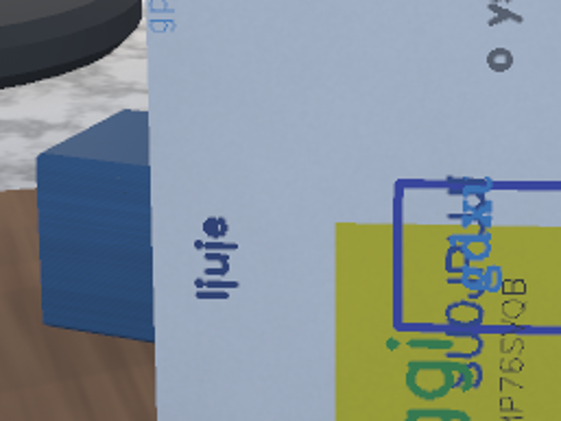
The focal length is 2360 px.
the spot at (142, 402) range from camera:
41 centimeters
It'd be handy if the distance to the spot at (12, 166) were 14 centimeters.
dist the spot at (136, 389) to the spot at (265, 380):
13 centimeters
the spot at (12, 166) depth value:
59 centimeters
